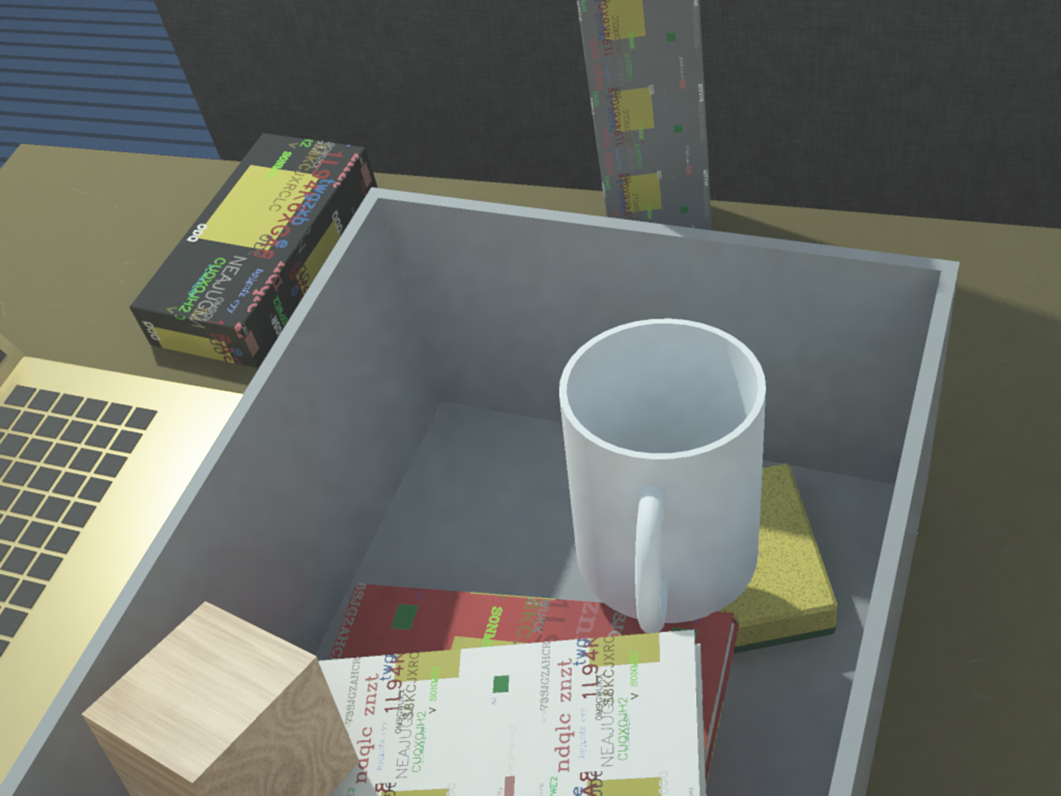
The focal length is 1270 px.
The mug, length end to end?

I'd say 13.6 centimetres.

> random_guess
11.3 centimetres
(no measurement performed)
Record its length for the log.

Looks like 13.6 centimetres.

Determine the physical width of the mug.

I'd put it at 8.3 centimetres.

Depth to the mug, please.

Approximately 51.4 centimetres.

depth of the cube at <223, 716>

I'd say 45.6 centimetres.

